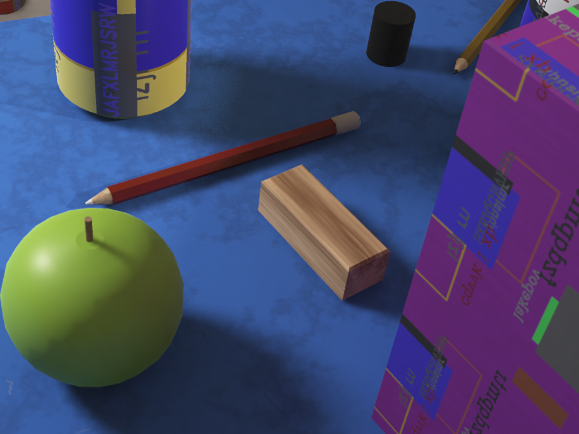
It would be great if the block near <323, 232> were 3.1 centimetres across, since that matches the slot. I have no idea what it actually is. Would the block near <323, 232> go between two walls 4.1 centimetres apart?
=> yes
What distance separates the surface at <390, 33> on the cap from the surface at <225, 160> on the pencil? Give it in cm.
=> 12.3 centimetres
